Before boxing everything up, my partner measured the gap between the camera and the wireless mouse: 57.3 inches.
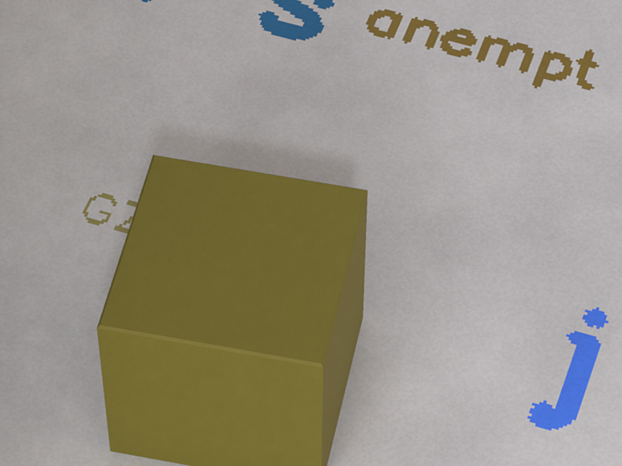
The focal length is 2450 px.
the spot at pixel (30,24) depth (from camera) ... 22.5 inches
